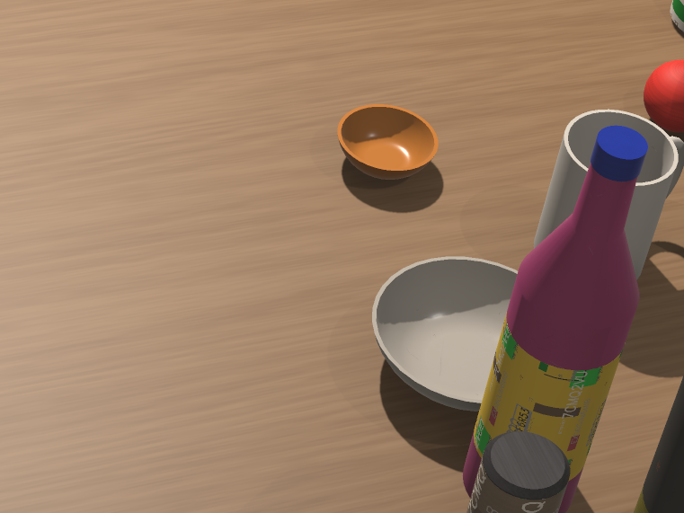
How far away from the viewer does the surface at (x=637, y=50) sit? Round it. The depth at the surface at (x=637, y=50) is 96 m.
I think there's been a mix-up: it looks like 1.8 m, not 96 m.
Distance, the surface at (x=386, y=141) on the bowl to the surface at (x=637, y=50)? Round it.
about 0.3 m
